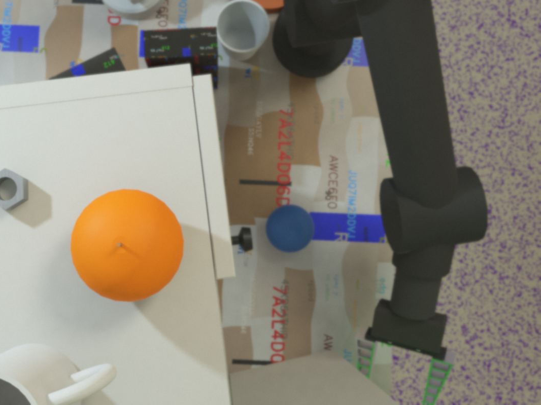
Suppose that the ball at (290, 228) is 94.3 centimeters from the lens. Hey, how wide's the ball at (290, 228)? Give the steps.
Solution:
Distance = 94.3 cm (given)
Edge pixels: (265, 228), (313, 228)
Size in pixels = 313 - 265 = 48 px
Focal length ~ 700 px
Real size = distance * size in pixels / focal length = 94.3 * 48 / 700 = 6.5 cm
